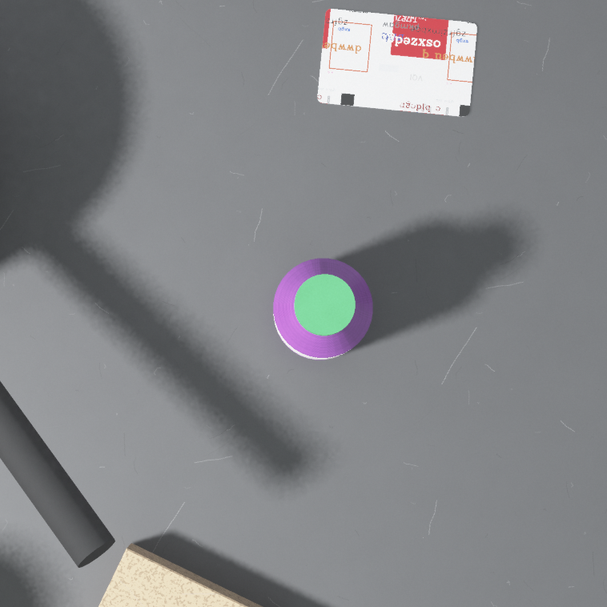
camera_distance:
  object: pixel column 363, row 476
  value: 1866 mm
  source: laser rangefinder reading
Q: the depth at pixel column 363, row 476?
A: 1866 mm
